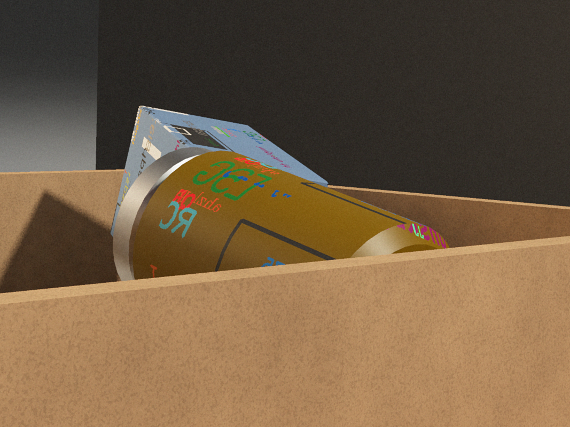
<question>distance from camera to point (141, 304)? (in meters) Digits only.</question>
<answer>0.351</answer>
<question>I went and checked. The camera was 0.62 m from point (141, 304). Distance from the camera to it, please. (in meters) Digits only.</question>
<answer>0.62</answer>
